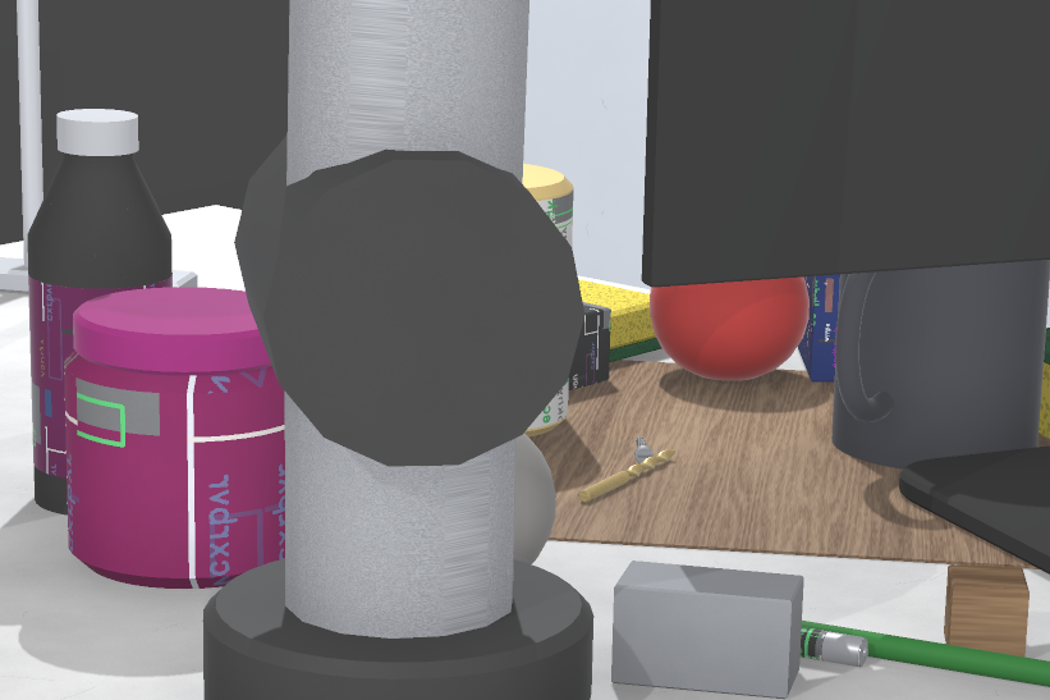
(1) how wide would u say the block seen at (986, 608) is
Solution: About 29 mm across.
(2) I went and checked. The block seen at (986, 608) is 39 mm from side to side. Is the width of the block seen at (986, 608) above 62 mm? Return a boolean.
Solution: false
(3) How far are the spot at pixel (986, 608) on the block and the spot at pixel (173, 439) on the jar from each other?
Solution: It comes to 398 mm.
